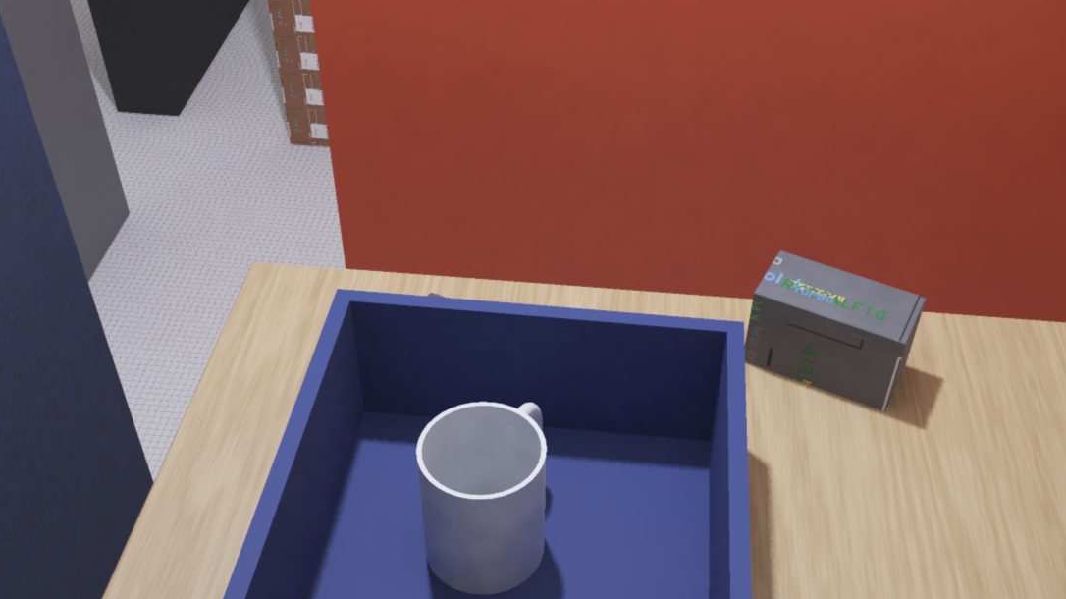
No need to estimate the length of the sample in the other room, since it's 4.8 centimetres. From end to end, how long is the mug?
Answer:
approx. 13.1 centimetres
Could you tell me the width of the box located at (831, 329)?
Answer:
approx. 12.9 centimetres
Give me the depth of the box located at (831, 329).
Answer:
approx. 92.9 centimetres
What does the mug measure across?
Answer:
approx. 8 centimetres
